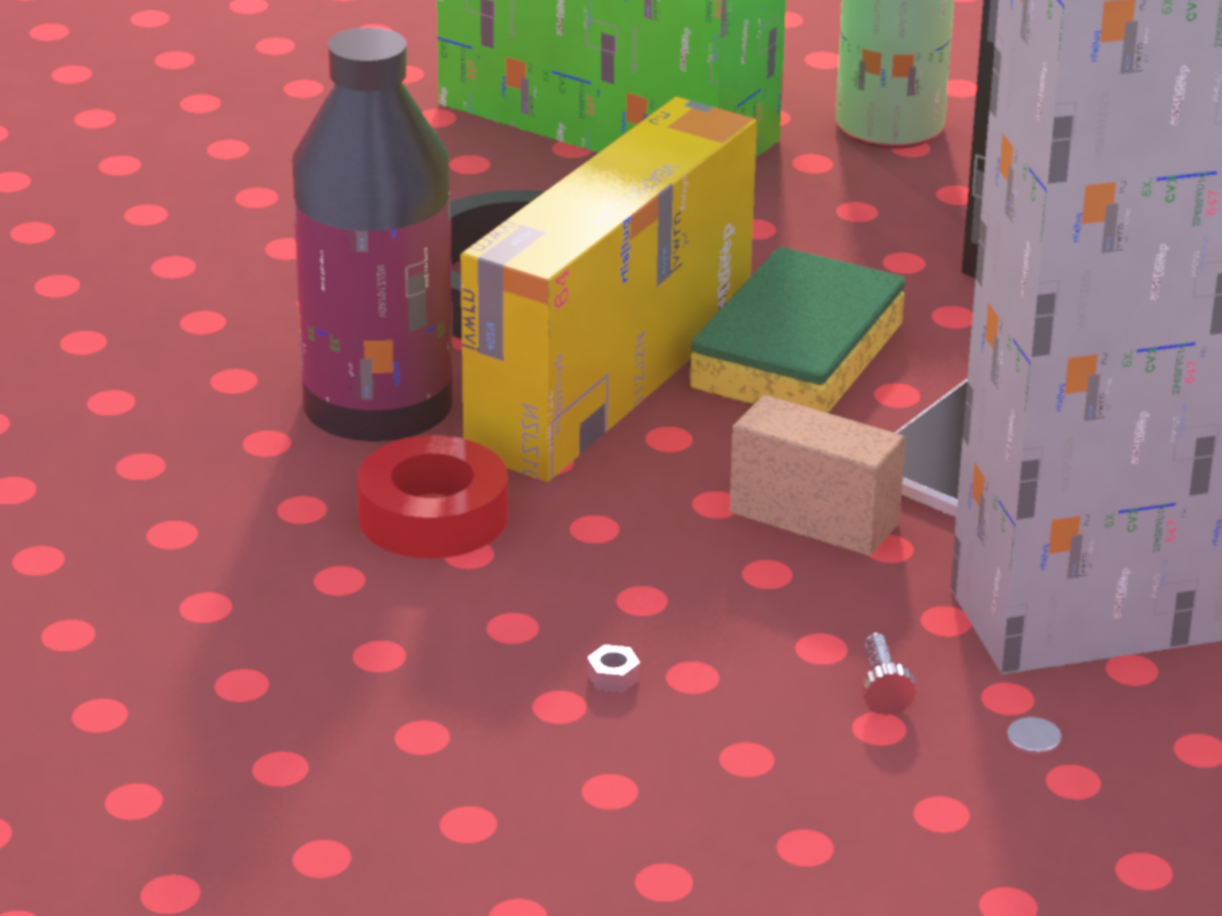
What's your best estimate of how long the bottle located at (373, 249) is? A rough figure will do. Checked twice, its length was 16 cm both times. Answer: Along its longest axis, the bottle located at (373, 249) measures 16 cm.
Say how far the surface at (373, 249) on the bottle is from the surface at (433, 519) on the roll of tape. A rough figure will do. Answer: From the surface at (373, 249) on the bottle to the surface at (433, 519) on the roll of tape it is 11 cm.
